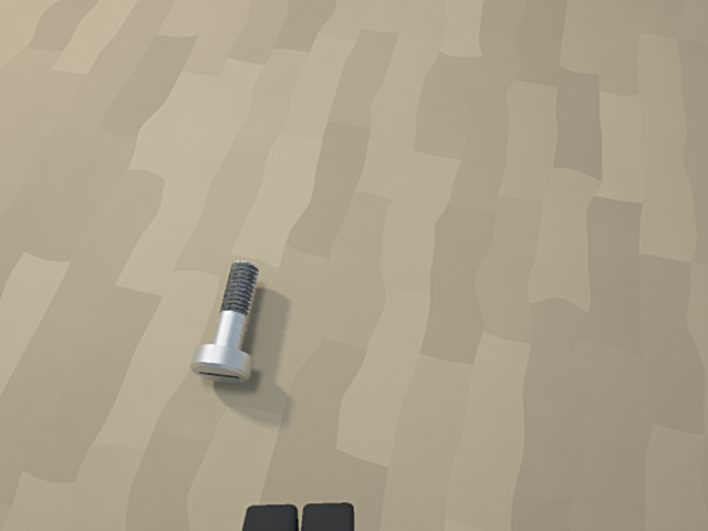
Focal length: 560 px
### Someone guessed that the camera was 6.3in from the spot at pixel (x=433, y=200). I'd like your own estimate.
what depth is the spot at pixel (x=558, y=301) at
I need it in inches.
7.8

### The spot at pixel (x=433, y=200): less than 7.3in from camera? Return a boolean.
false

